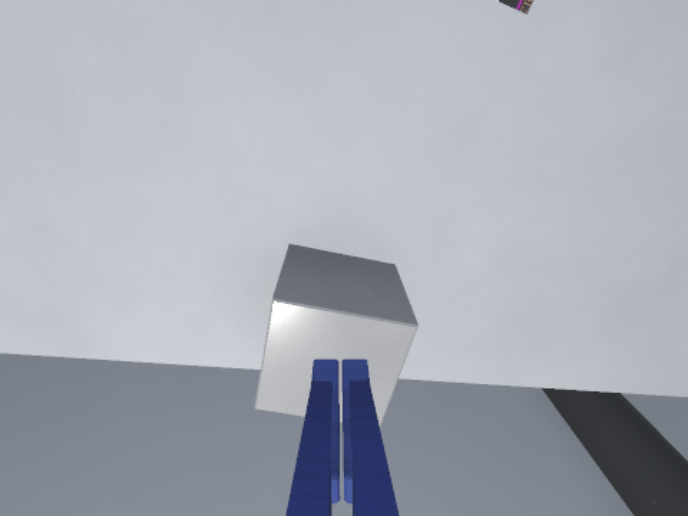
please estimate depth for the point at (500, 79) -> 123 mm
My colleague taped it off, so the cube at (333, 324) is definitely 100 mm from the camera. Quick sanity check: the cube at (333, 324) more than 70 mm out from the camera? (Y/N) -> Y
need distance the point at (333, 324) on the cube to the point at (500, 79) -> 94 mm
